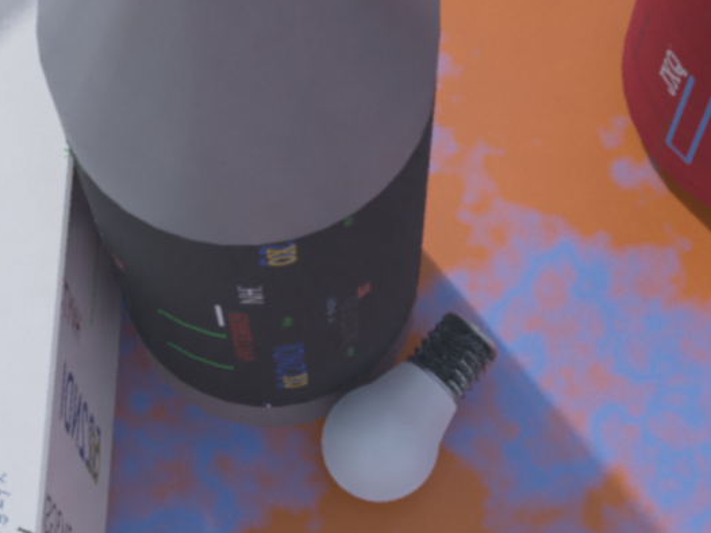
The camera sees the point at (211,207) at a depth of 260 mm.
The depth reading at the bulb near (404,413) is 349 mm.
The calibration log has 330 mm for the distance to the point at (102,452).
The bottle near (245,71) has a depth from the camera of 225 mm.
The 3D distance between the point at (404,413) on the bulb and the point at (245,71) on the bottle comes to 114 mm.
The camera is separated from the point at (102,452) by 330 mm.
